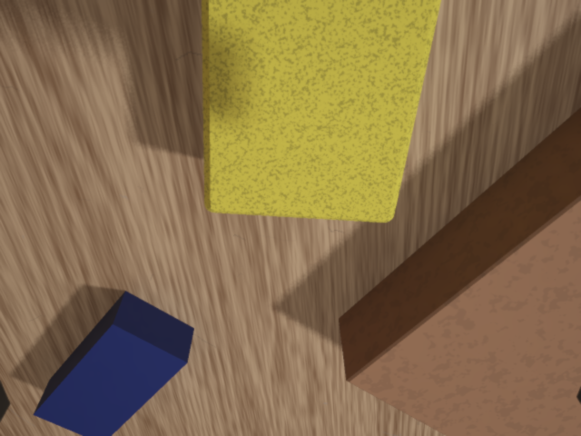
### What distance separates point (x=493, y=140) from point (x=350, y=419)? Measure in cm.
15.7cm

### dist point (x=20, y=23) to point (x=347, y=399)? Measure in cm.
20.7cm

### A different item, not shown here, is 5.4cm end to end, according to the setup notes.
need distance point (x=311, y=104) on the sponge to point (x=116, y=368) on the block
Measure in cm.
14cm

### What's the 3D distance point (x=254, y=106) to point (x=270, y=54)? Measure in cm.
1.4cm

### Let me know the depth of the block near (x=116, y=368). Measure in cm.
21.2cm

